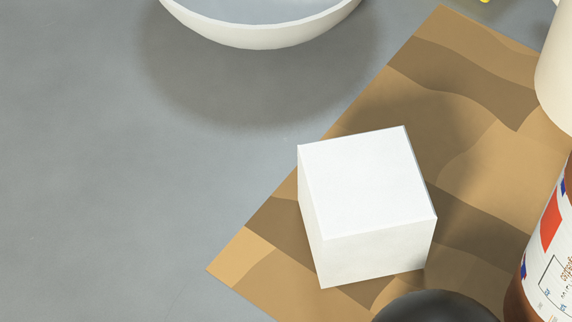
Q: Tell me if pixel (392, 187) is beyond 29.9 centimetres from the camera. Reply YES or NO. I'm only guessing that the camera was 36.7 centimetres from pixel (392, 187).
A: YES.
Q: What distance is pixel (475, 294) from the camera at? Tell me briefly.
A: Its depth is about 41.4 centimetres.
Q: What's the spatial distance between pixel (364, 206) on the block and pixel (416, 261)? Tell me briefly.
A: roughly 5 centimetres
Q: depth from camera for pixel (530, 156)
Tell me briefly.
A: Somewhere near 45.7 centimetres.
